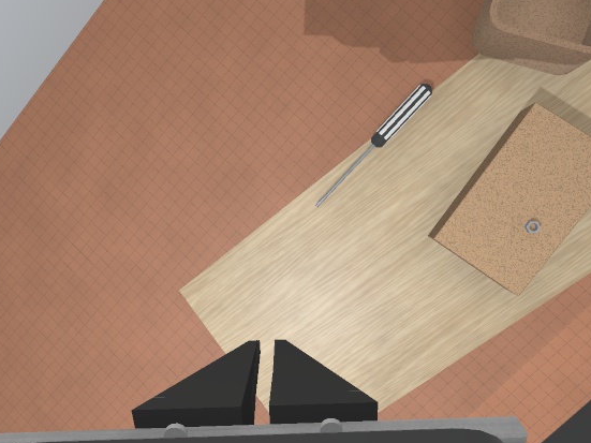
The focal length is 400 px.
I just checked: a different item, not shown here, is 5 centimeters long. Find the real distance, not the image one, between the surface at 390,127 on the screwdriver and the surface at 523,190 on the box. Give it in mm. 126
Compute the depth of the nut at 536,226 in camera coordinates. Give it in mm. 338
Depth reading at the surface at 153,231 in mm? 432
